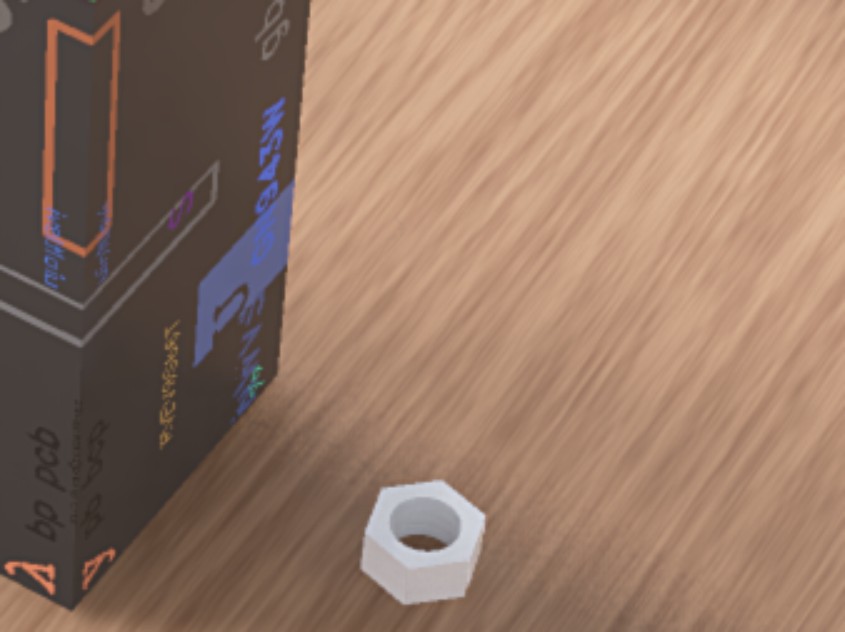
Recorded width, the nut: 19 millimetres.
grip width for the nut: 19 millimetres.
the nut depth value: 696 millimetres.
